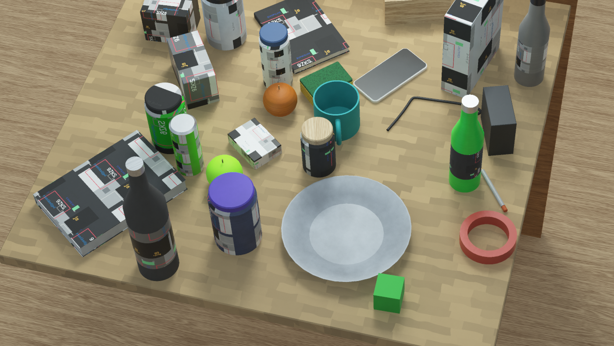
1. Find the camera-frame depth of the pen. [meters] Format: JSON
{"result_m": 2.53}
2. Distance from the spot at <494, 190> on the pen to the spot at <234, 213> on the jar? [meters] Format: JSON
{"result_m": 0.51}
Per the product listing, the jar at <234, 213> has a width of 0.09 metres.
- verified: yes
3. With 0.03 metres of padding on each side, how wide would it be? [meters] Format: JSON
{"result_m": 0.15}
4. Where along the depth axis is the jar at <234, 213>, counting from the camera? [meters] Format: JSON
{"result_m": 2.45}
